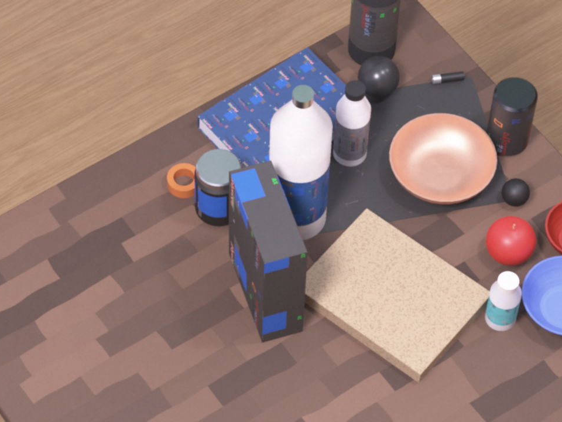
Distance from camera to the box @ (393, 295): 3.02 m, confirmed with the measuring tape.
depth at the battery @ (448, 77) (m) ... 3.25
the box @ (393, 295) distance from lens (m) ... 3.02
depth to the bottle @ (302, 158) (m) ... 2.92
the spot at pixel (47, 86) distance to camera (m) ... 4.33
